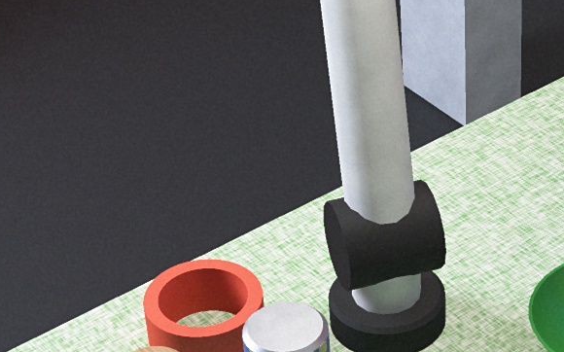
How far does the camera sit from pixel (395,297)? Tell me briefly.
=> It's roughly 5.1 feet from the lens.
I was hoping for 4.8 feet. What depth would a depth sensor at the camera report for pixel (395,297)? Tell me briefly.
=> It's about 5.1 feet away.
